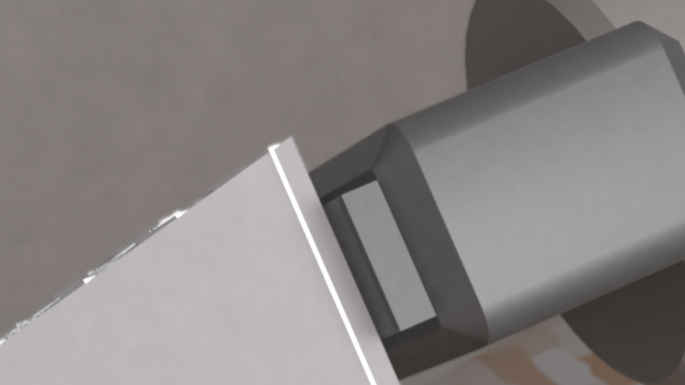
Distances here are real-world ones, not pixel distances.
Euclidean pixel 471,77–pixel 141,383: 9.4 cm.
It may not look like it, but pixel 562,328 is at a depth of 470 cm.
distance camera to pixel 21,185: 421.3 cm.
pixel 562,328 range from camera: 470 cm.
